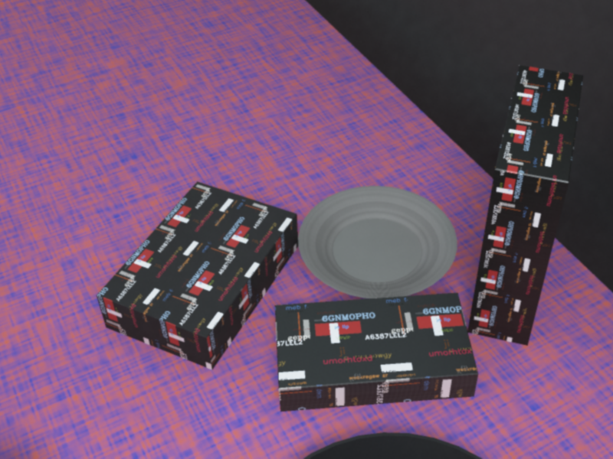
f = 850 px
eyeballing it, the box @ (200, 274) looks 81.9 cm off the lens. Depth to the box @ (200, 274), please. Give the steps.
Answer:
Physical size ≈ 18.4 cm
Edges: (146, 344), (247, 198)
Size in pixels = √((247 - 146)² + (344 - 198)²) = 178 px
Depth = focal length × physical size / size in pixels = 850 × 18.4 / 178 = 87.9 cm
